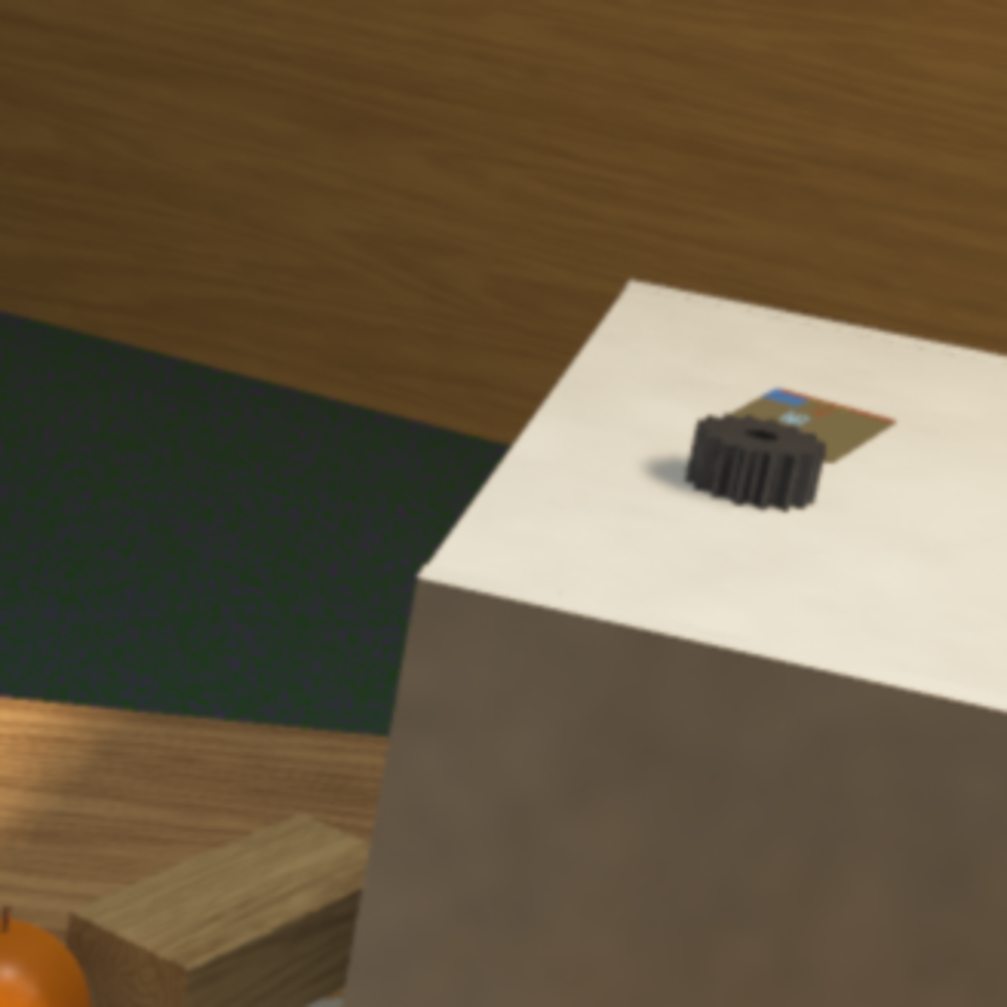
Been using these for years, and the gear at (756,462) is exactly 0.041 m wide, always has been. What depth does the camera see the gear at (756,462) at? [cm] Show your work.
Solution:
True size = 4.1 cm (as stated)
Opposite edges: (690, 448), (819, 477)
Size in the image = sqrt((819 - 690)^2 + (477 - 448)^2) = 132 px
Focal length: about 3080 px
Depth = focal length * true size / size in the image = 3080 * 4.1 / 132 = 95.7 cm
